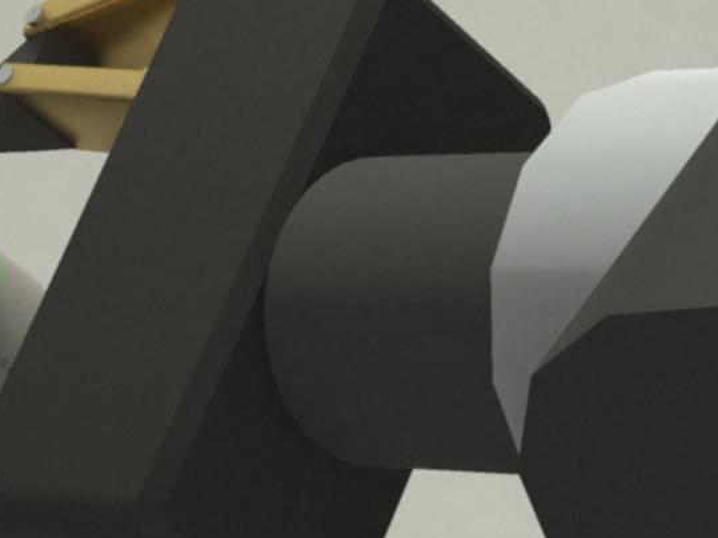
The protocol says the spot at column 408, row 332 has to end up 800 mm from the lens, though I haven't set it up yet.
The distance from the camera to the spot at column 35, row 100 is 788 mm.
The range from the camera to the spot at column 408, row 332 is 649 mm.
